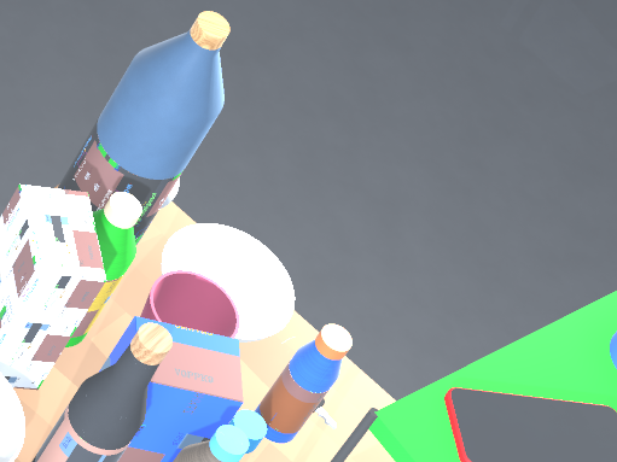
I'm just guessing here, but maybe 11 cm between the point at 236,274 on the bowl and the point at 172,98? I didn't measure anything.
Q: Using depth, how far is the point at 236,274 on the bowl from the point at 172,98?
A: roughly 29 cm
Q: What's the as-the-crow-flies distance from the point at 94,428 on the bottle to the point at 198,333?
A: roughly 15 cm
